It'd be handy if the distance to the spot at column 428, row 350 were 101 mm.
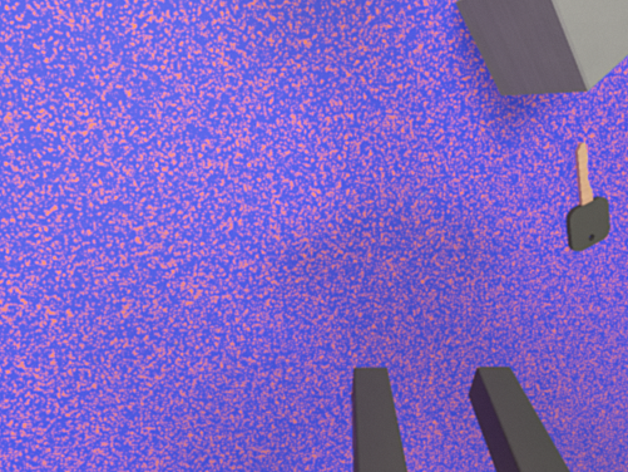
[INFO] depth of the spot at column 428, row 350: 236 mm.
